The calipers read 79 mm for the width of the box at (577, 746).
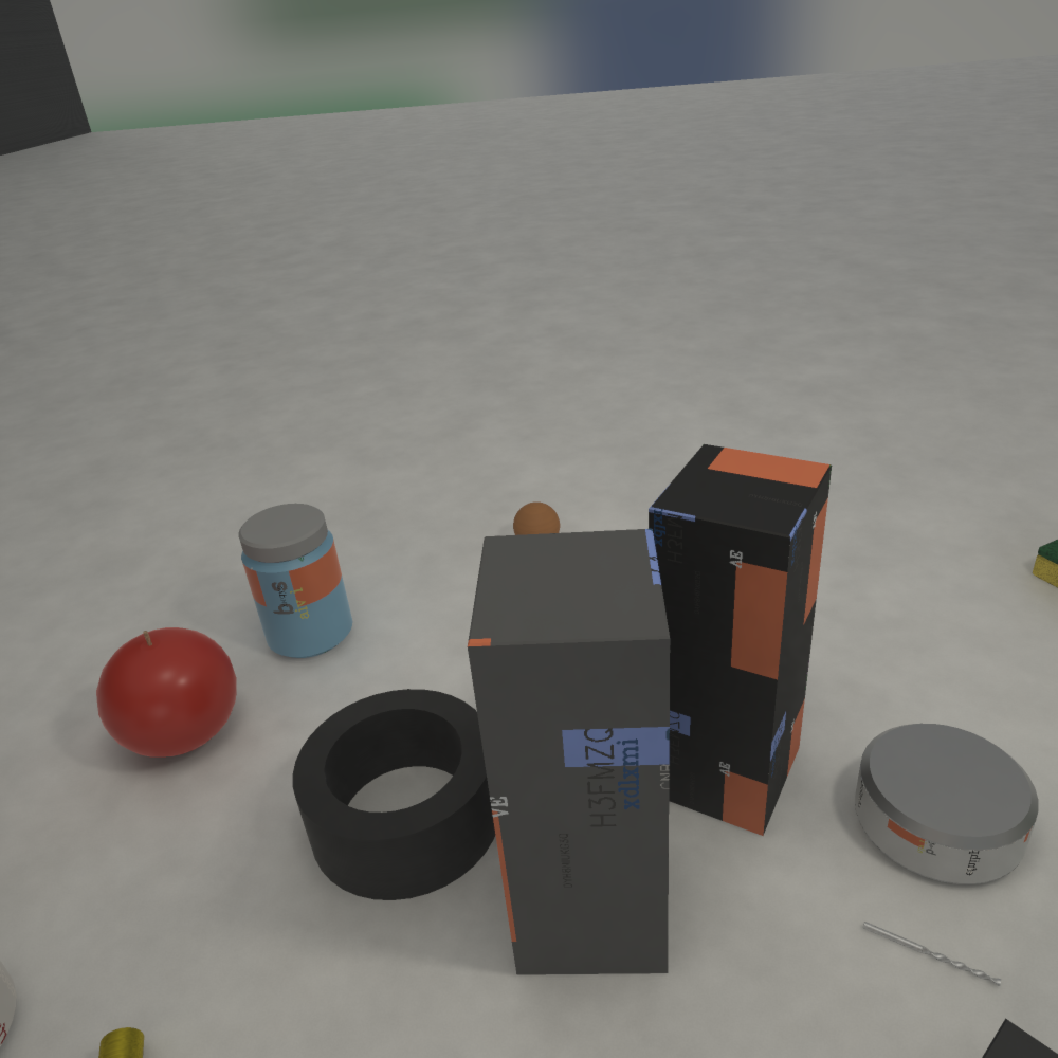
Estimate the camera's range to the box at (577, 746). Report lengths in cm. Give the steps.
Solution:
True size ≈ 7.9 cm (your figure)
Edge pixels: (483, 753), (669, 751)
Size in the image = √((669 − 483)² + (753 − 751)²) = 186 px
Focal length ≈ 860 px
Distance = focal length × true size / size in the image = 860 × 7.9 / 186 = 36.5 cm
